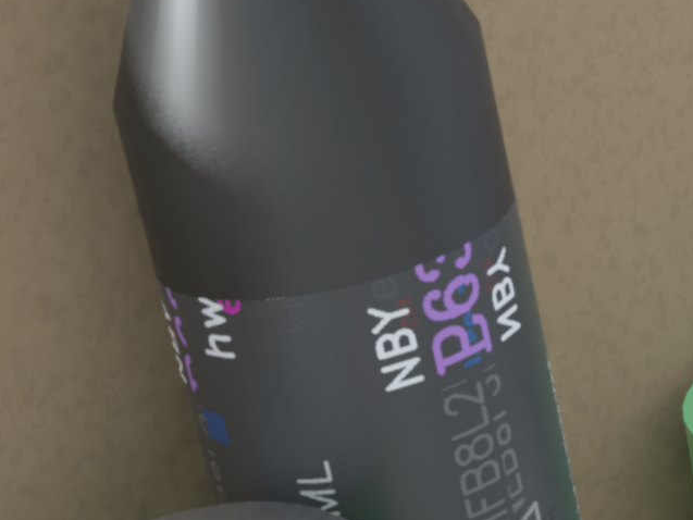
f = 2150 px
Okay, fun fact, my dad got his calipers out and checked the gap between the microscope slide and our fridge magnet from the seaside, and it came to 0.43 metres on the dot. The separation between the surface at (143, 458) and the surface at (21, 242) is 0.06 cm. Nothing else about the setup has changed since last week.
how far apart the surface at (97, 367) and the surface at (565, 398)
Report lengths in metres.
0.15 metres.
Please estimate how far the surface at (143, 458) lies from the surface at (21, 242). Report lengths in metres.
About 0.06 metres, going by the photo. Is 0.06 cm a typo?
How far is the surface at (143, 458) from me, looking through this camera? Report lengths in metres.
0.47 metres.
